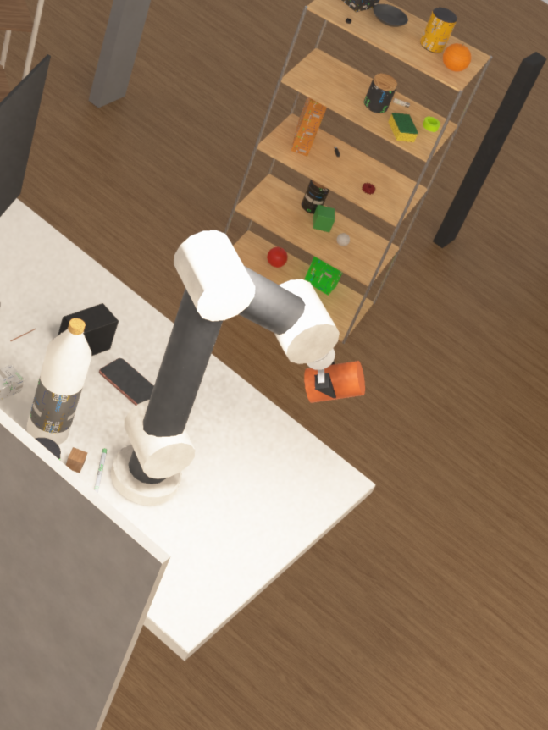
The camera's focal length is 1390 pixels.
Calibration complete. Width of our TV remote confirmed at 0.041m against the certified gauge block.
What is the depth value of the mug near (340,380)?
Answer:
I'd say 2.83m.
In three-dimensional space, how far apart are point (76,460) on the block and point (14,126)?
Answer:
Approximately 0.7m.
